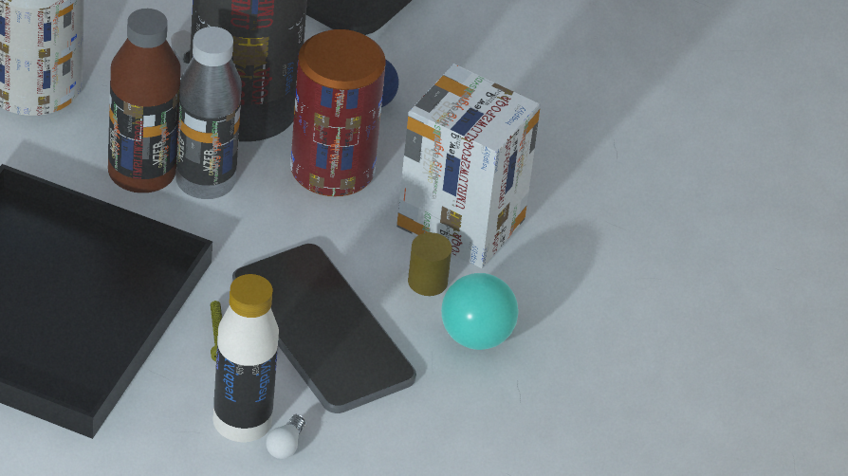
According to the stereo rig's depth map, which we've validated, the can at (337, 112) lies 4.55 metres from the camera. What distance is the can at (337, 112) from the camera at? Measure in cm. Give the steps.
Depth ≈ 455.0 cm (your figure)
There's nothing to calculate: the depth is 455.0 cm.
